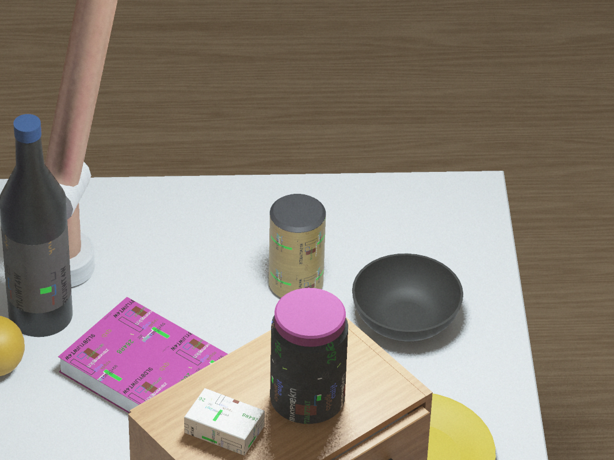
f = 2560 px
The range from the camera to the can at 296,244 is 299 centimeters.
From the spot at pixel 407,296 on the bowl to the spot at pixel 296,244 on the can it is 16 centimeters.
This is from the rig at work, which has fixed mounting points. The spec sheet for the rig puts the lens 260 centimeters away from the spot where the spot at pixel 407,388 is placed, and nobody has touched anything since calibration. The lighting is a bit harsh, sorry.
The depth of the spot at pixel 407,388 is 260 centimeters.
